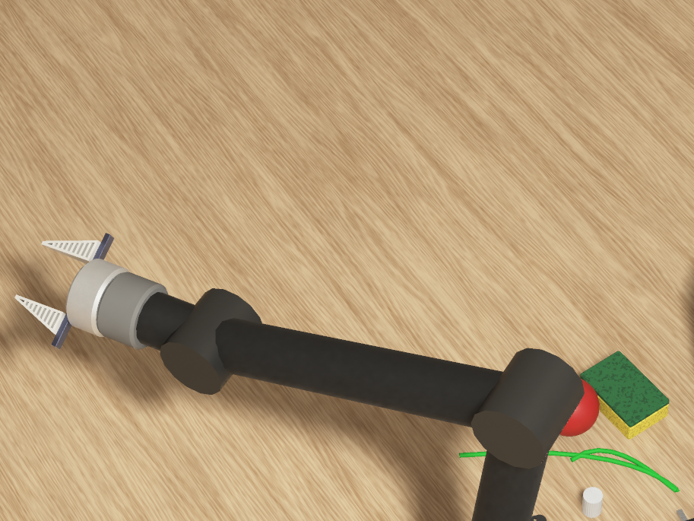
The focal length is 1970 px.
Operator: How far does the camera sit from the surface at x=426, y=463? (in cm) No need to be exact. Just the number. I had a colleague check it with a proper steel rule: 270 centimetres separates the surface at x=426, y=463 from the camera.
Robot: 270
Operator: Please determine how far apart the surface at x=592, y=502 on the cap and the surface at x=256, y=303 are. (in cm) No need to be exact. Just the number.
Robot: 60
